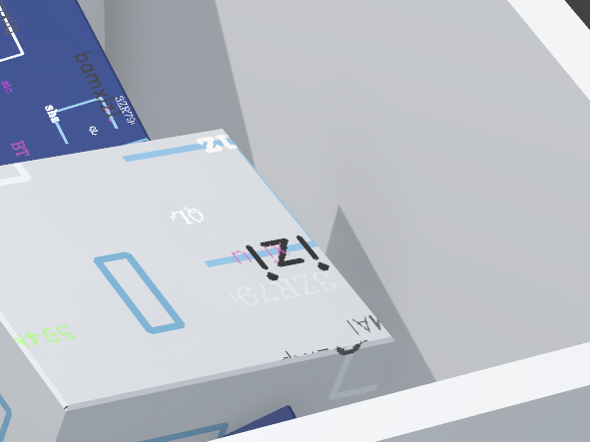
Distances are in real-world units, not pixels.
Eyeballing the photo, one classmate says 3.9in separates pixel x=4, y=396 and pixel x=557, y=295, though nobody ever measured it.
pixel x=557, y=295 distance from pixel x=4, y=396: 4.9in.
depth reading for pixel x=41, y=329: 29in.
